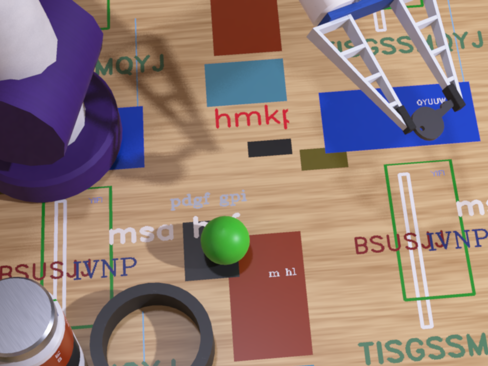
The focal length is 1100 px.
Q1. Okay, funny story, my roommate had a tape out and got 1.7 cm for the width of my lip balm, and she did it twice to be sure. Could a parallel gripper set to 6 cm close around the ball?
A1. yes

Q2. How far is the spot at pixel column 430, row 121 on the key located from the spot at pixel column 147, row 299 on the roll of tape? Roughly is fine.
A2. 27 cm

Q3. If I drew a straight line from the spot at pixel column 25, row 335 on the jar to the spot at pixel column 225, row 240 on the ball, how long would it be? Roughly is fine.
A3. 19 cm

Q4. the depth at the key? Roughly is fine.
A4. 81 cm

